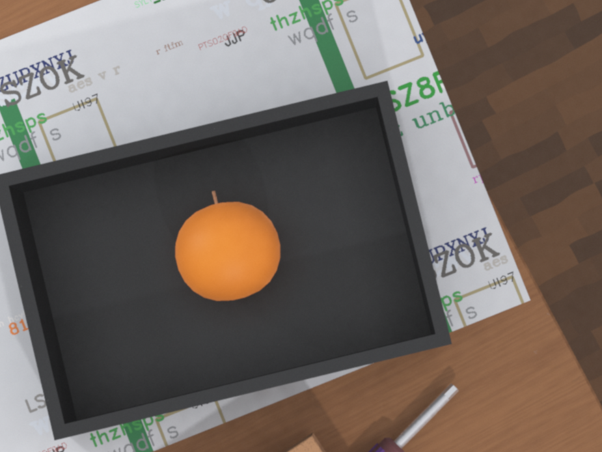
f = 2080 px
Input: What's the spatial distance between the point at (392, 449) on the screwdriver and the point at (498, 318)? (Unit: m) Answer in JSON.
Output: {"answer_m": 0.13}
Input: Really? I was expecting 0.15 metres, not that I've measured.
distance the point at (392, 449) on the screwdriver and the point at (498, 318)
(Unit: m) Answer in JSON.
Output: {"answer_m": 0.13}
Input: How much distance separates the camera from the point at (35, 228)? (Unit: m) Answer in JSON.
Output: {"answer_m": 1.61}
